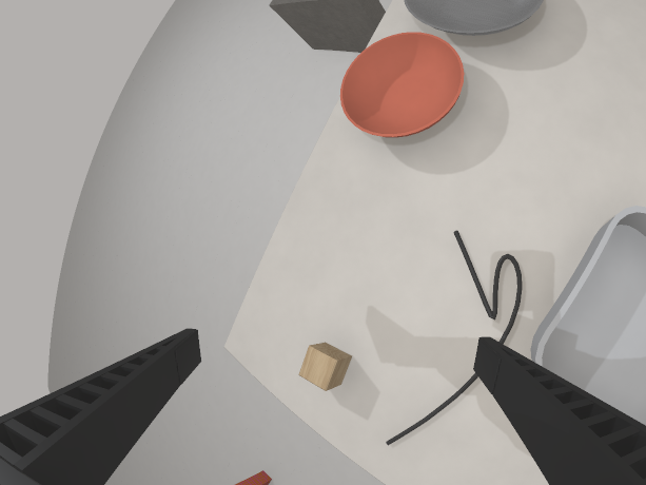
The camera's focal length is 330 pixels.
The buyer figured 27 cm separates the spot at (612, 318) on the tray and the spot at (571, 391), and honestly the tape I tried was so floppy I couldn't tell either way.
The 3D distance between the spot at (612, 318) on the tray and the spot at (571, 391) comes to 23 cm.
